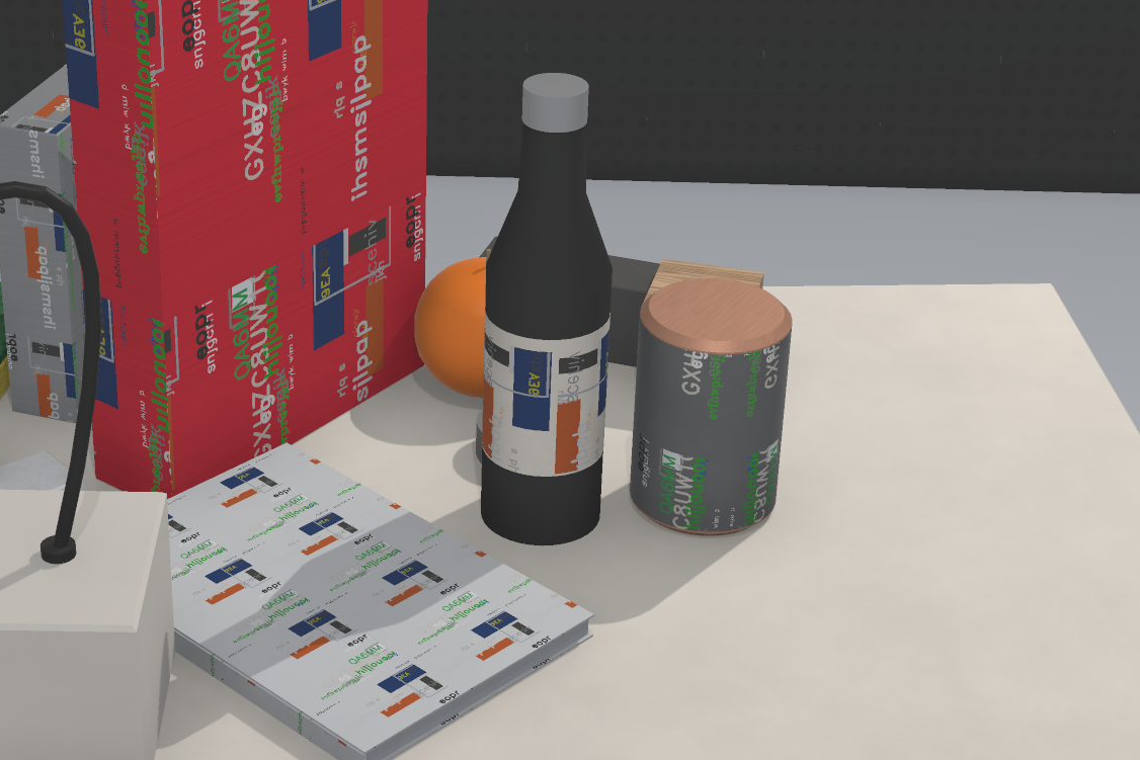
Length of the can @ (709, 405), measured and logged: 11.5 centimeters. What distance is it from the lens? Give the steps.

Actual size = 11.5 cm (given)
Edges: (696, 535), (719, 279)
Apparent size = √((719 − 696)² + (535 − 279)²) = 257 px
Focal length ≈ 2390 px
Distance = focal length × actual size ÷ apparent size = 2390 × 11.5 ÷ 257 = 106.9 cm
